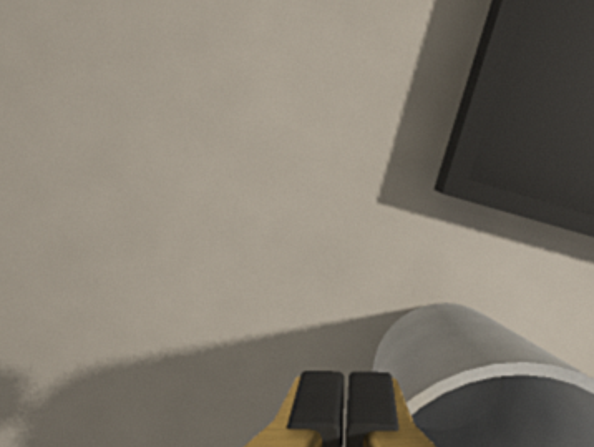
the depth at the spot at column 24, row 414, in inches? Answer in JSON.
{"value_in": 9.7}
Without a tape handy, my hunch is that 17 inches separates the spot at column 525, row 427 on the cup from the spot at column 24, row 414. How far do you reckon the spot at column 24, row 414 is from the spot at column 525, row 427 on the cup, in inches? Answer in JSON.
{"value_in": 7.6}
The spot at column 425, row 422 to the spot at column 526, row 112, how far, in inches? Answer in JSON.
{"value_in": 4.9}
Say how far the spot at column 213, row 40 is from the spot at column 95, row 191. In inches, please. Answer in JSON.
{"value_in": 2.7}
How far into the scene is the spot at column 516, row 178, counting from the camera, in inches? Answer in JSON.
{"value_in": 8.7}
